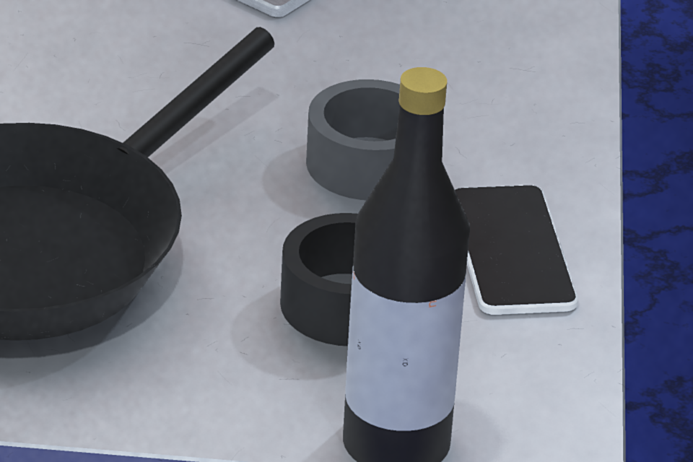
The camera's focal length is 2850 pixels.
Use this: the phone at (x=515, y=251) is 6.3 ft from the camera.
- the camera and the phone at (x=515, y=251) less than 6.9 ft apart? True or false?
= True
